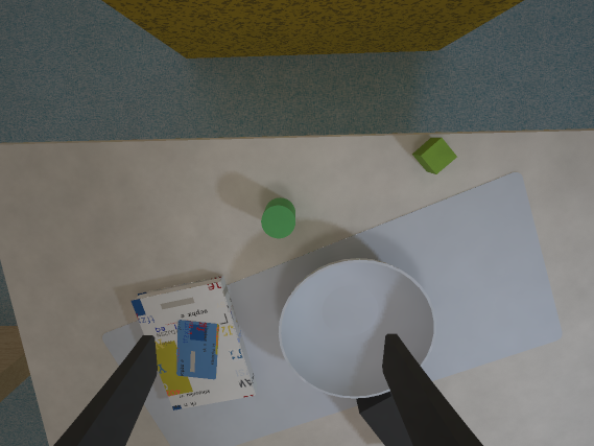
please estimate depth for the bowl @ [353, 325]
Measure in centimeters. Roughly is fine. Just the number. 44
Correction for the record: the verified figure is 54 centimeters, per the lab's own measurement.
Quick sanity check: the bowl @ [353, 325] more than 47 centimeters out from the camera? Yes
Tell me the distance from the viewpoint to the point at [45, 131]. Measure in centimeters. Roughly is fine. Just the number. 155
